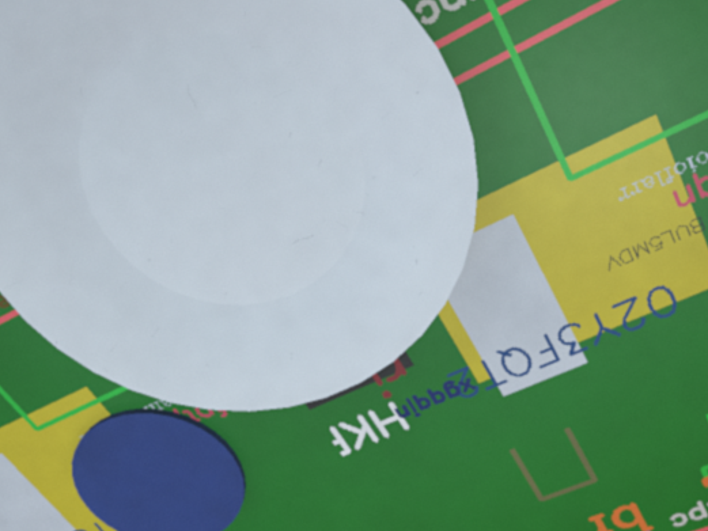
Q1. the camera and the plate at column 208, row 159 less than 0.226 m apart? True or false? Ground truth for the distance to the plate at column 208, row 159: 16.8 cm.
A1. true

